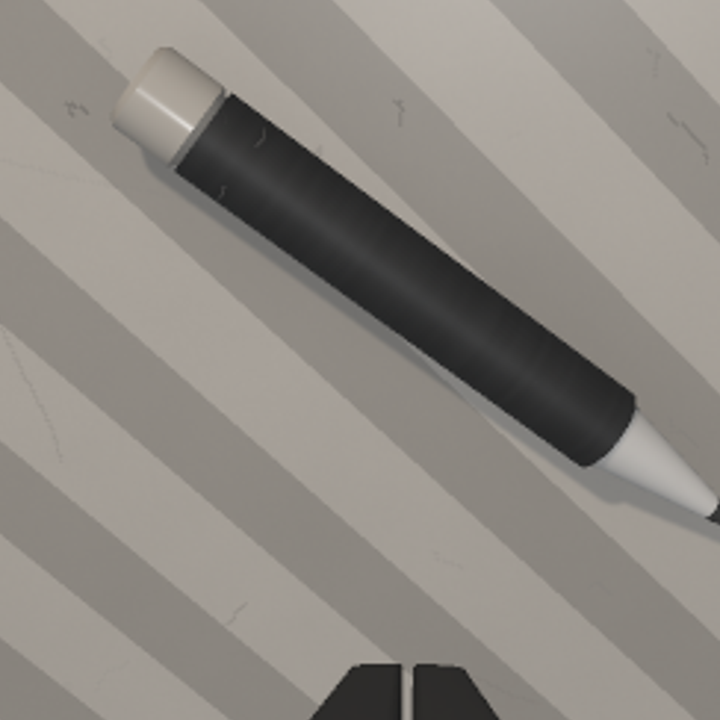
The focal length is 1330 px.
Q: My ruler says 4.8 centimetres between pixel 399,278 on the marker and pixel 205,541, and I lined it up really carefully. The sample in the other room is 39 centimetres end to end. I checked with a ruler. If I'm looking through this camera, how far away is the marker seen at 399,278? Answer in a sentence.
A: Seen from the camera, the marker seen at 399,278 lies at a depth of 14.6 centimetres.
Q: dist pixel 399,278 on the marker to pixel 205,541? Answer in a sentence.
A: The distance from pixel 399,278 on the marker to pixel 205,541 is 4.8 centimetres.
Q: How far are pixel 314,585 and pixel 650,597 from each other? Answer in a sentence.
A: Going straight from pixel 314,585 to pixel 650,597 covers 4.4 centimetres.
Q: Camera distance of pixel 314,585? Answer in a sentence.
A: The z-distance from the camera to pixel 314,585 is 17.4 centimetres.
